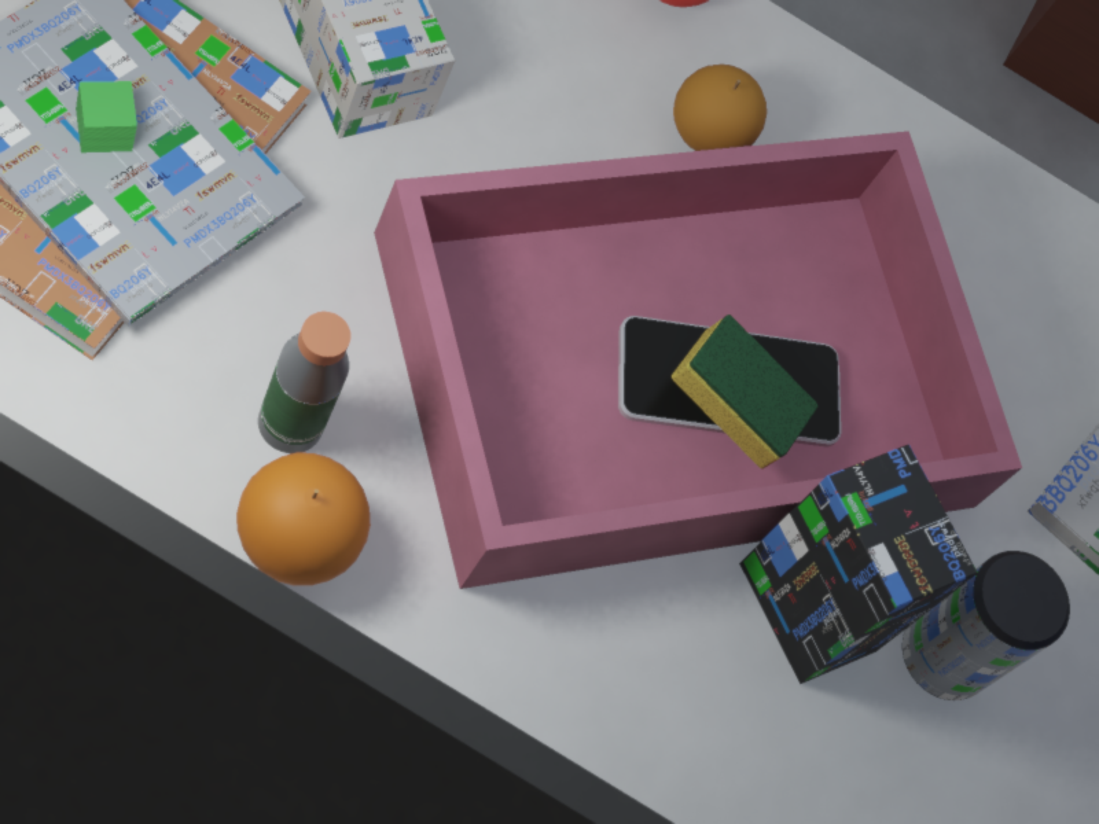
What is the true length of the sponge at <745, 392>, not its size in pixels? I'd put the sponge at <745, 392> at 0.09 m.
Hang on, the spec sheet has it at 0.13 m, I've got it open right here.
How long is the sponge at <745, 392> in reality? 0.13 m end to end.
